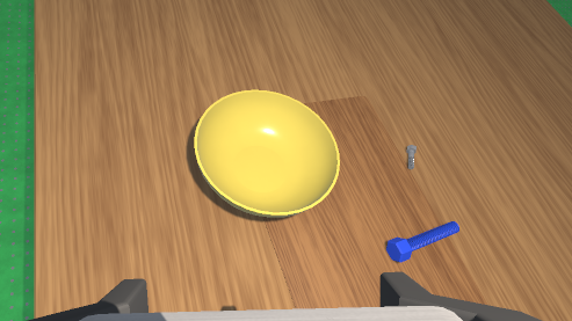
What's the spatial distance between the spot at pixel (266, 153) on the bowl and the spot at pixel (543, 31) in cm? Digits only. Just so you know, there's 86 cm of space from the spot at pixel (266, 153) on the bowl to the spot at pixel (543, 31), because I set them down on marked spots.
86
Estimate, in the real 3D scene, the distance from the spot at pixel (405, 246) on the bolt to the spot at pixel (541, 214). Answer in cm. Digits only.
30.1
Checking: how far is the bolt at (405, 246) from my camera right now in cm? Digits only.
50.2
